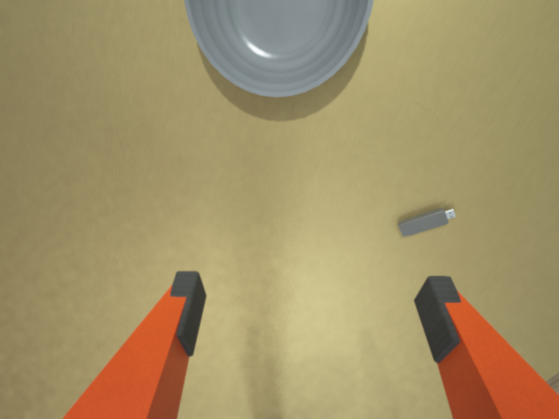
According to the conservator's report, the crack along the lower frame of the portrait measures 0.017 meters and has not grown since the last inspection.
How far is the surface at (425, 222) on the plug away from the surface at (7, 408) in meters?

0.85 meters

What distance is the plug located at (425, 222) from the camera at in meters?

0.257 meters

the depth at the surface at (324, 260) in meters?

0.302 meters

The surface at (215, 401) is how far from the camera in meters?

0.459 meters

